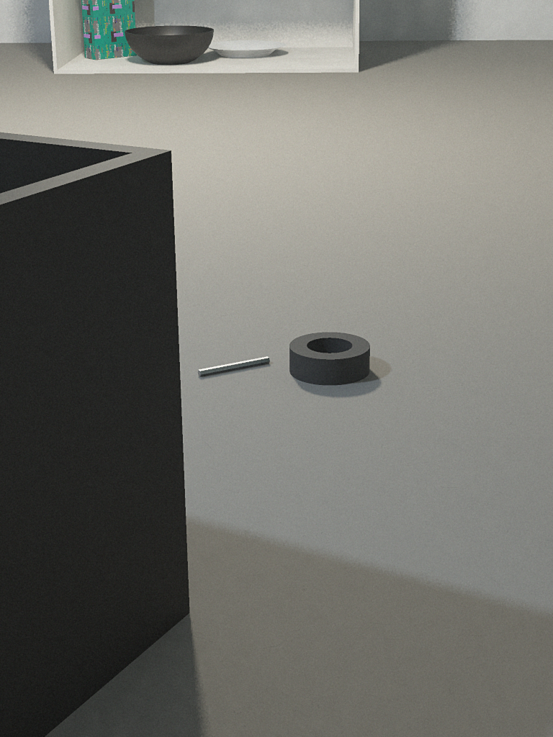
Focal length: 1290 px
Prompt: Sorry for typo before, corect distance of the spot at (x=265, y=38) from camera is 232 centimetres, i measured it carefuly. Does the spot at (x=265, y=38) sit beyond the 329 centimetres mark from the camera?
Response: No.

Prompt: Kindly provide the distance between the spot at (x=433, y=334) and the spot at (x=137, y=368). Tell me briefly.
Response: 42.8 centimetres

